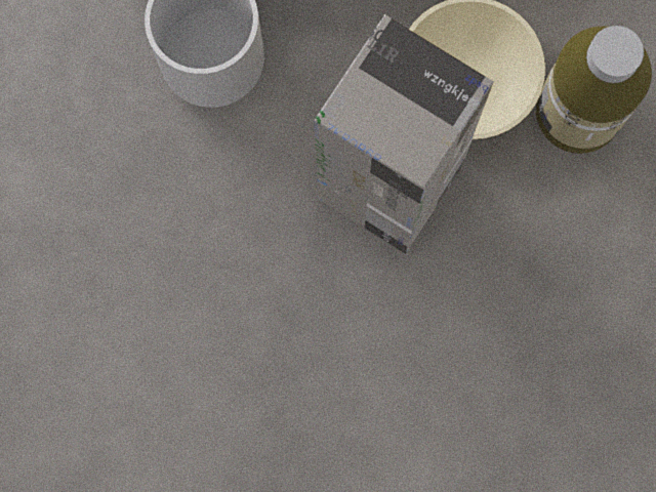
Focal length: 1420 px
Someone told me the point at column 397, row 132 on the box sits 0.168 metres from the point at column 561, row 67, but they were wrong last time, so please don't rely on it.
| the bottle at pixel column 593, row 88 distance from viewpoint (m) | 0.83 |
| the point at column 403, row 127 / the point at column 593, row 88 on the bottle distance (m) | 0.155 |
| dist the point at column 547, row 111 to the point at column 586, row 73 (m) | 0.073 |
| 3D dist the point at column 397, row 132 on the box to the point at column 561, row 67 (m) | 0.161 |
